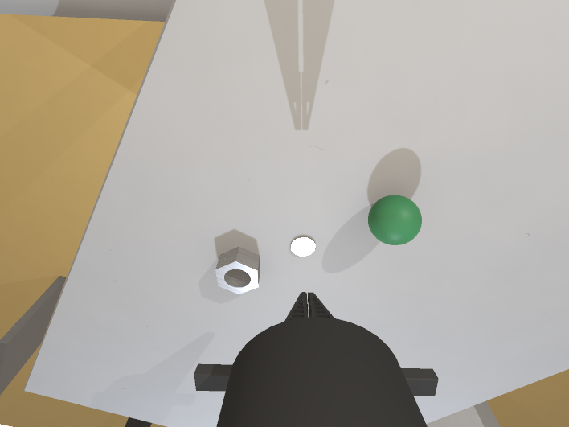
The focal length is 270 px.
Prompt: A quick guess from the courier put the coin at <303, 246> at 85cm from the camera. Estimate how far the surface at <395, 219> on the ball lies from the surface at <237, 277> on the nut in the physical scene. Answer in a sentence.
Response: They're about 16cm apart.

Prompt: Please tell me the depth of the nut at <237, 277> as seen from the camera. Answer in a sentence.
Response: The depth is 27cm.

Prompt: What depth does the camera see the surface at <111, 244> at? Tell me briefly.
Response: 26cm or so.

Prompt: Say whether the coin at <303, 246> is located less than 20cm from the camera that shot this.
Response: nope

